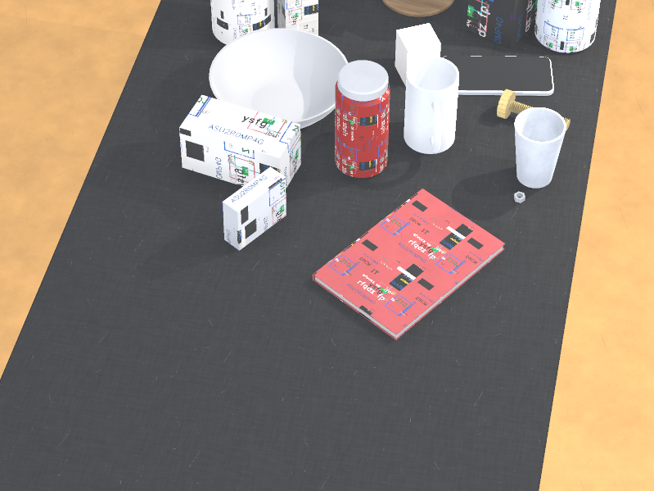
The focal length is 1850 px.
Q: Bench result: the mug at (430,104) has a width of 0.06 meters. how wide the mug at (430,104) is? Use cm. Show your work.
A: Actual size ~ 6.0 cm (as stated)
So the width is 6.0 cm.
